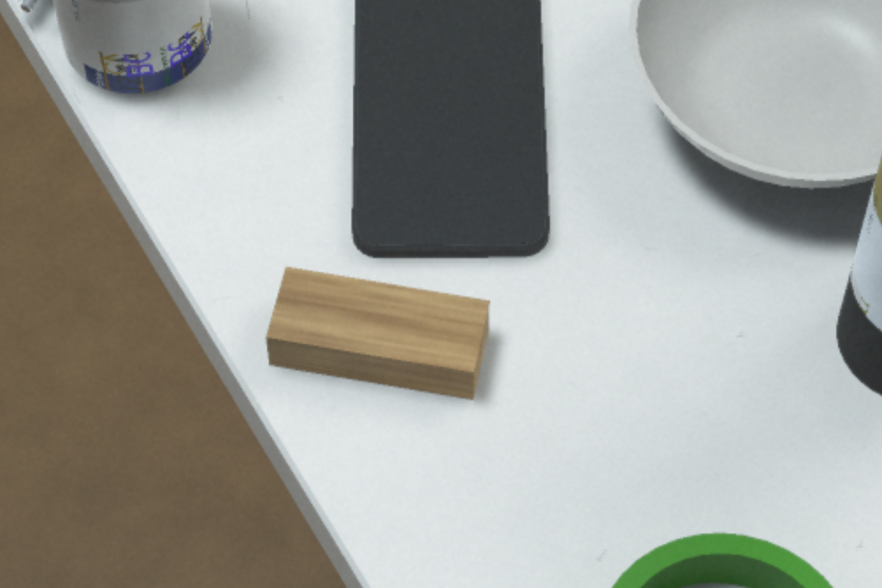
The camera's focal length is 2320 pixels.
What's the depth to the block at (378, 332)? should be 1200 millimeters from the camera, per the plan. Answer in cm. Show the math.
Actual size ≈ 8.0 cm
Edge pixels: (273, 315), (484, 350)
Size in pixels = √((484 - 273)² + (350 - 315)²) = 214 px
Depth = focal length × actual size / size in pixels = 2320 × 8.0 / 214 = 86.7 cm
